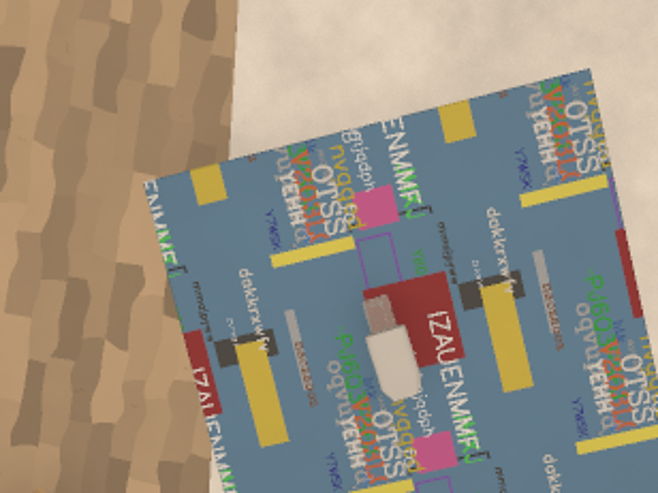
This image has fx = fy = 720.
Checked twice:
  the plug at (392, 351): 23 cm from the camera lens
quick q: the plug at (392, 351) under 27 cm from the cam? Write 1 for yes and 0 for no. 1
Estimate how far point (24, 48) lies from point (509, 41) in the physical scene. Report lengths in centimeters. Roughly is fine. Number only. 20
